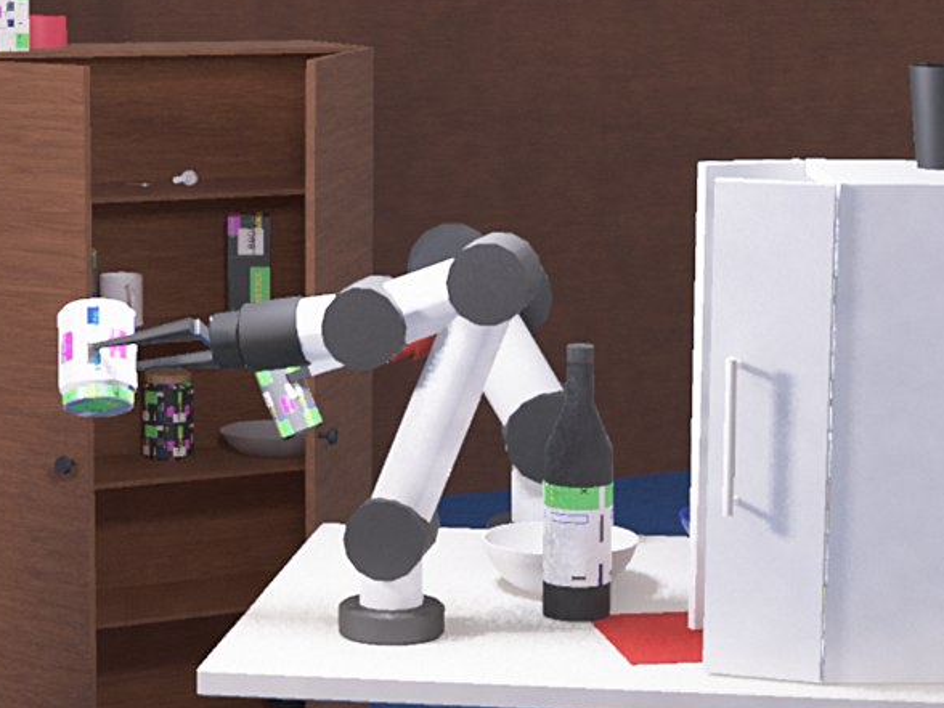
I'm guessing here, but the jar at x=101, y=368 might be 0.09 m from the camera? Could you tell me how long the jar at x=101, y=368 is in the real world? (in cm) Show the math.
Distance ≈ 316.5 cm
Opposite edges: (97, 301), (97, 416)
Size in pixels = 416 − 301 = 115 px
Focal length ≈ 2950 px
Real size = distance × size in pixels / focal length = 316.5 × 115 / 2950 = 12.3 cm
